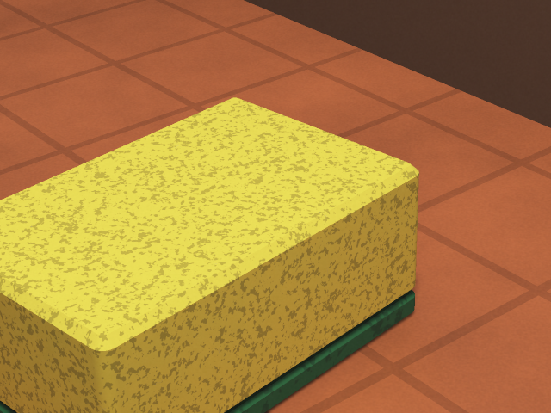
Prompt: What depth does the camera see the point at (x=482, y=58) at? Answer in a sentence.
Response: The camera depth at the point at (x=482, y=58) is 67.3 cm.

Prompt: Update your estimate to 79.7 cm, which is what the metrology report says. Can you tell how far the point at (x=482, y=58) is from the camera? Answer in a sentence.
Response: The camera sees the point at (x=482, y=58) at a depth of 79.7 cm.

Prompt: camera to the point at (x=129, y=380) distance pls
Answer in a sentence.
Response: Relative to the camera, the point at (x=129, y=380) sits at a depth of 27.7 cm.

